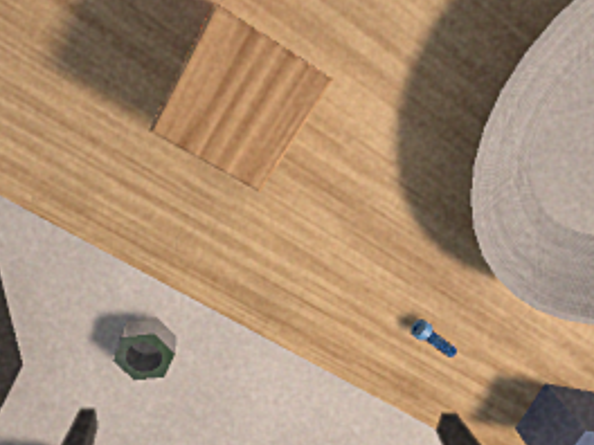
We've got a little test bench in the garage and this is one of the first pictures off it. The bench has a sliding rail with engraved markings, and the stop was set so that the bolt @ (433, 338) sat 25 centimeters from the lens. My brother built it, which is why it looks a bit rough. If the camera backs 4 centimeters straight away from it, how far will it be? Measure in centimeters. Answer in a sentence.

It works out to 29 centimeters.

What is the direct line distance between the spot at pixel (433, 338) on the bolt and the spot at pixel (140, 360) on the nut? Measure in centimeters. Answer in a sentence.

From the spot at pixel (433, 338) on the bolt to the spot at pixel (140, 360) on the nut it is 13.8 centimeters.

